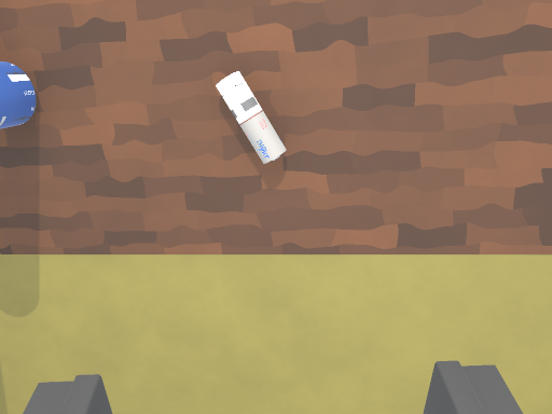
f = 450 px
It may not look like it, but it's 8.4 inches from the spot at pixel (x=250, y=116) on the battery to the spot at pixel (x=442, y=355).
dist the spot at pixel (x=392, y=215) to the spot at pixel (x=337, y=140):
2.4 inches
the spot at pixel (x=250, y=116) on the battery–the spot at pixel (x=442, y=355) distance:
8.4 inches
